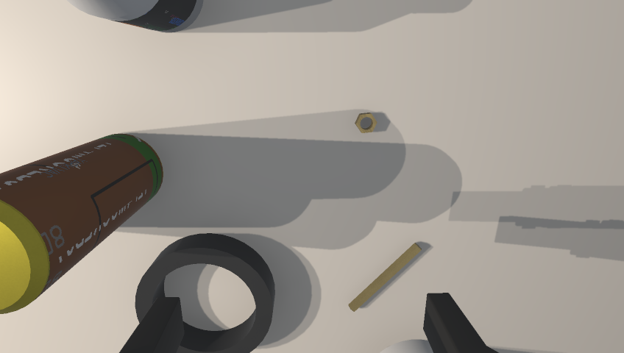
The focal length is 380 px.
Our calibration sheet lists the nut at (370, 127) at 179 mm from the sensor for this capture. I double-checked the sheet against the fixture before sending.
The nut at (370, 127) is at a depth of 179 mm.
